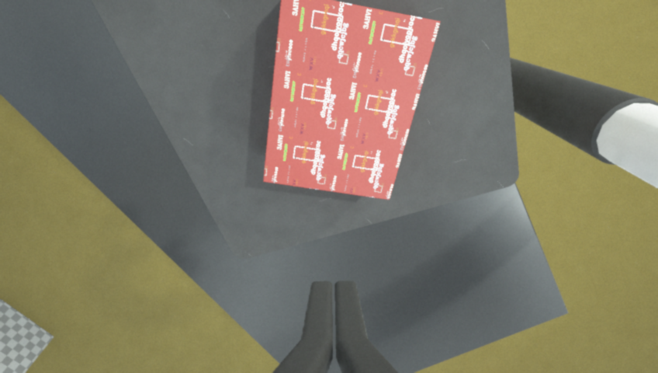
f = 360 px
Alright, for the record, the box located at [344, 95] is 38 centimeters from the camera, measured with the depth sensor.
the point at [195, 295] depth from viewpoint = 182.2 centimeters
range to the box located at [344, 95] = 38 centimeters
